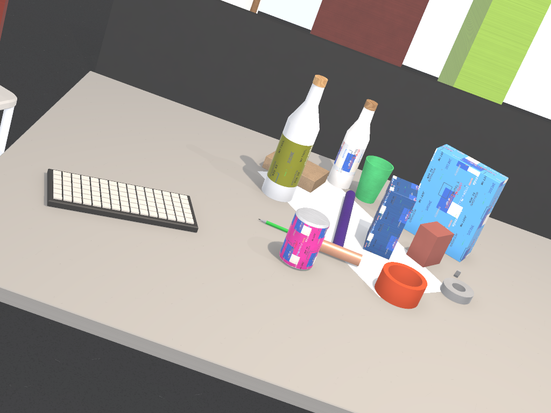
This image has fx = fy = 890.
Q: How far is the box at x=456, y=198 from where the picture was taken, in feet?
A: 6.8 ft
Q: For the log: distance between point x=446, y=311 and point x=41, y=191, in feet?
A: 2.8 ft
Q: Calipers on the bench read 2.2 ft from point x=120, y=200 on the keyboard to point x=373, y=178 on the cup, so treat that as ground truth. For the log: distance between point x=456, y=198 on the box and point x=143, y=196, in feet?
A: 2.4 ft
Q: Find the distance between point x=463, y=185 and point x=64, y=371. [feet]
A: 3.8 ft
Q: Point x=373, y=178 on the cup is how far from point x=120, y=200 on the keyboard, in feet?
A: 2.2 ft
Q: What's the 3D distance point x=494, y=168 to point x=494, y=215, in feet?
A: 0.5 ft
